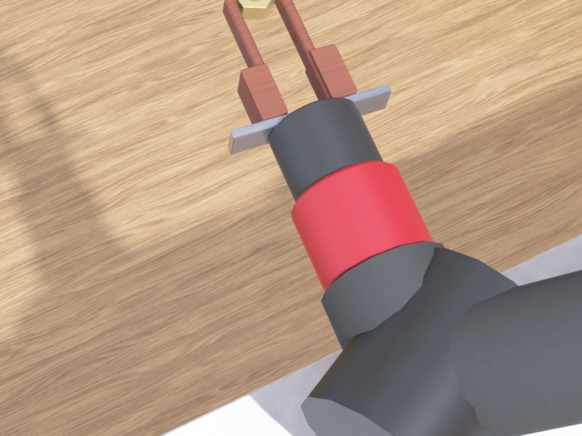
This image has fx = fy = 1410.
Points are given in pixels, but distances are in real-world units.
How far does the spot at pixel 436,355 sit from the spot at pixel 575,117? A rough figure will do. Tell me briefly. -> Just about 53 in.
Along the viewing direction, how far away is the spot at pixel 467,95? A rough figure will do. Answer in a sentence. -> It's about 82 in away.
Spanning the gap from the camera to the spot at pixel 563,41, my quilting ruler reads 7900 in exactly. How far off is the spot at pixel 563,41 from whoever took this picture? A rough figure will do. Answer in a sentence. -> I think there's been a mix-up: it looks like 83 in, not 7900 in.
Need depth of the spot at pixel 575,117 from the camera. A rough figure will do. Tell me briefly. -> Approximately 81 in.
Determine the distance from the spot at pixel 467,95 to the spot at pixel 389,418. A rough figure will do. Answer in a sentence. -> It comes to 54 in.
